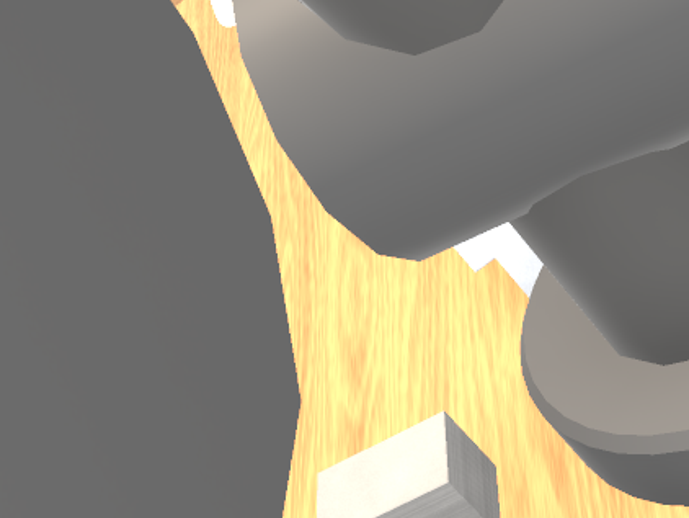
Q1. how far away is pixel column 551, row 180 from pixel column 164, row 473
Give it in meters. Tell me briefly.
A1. 0.31 m or so.

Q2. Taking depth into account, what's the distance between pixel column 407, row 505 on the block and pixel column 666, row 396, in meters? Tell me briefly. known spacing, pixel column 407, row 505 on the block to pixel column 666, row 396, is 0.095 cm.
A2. About 0.095 m, going by the photo. Is 0.095 cm a typo?

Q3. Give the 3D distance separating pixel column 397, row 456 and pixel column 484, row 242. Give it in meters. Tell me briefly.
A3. 0.087 m

